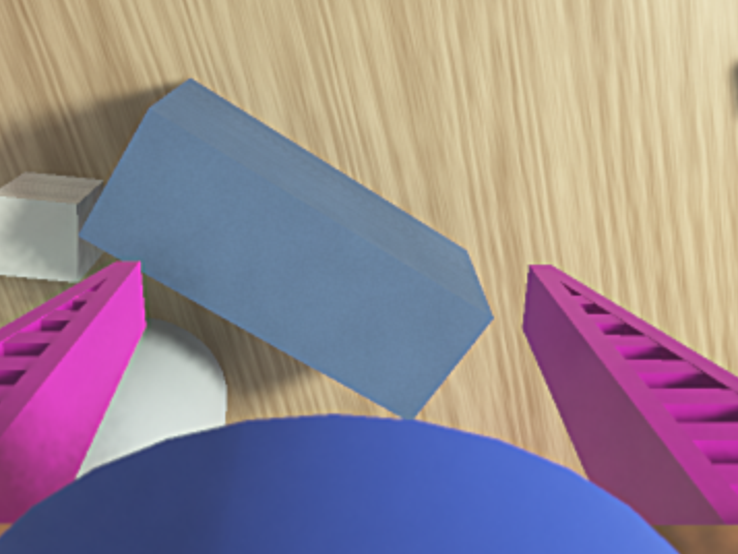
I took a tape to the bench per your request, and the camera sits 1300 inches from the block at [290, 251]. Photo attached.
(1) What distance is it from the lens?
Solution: That 1300 inches doesn't fit this picture. I'd estimate 7.3 inches.
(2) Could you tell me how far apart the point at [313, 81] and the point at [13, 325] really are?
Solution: Roughly 5.5 inches.
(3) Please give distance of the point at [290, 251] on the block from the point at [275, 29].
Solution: Roughly 2.7 inches.
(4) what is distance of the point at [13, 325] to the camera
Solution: Roughly 3.7 inches.
